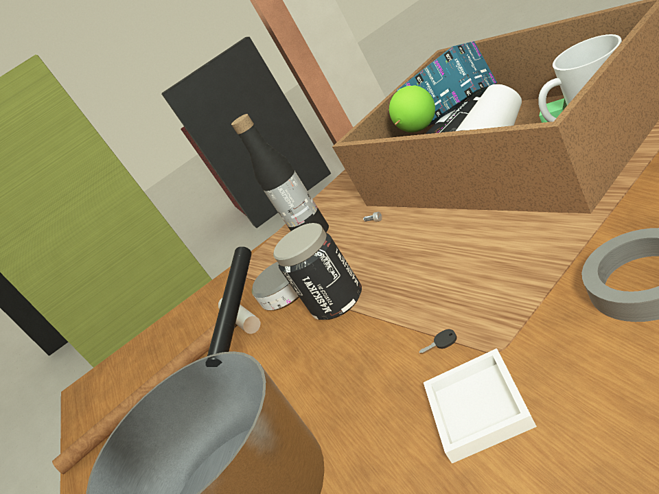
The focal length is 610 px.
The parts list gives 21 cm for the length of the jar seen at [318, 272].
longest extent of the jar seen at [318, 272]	21 cm
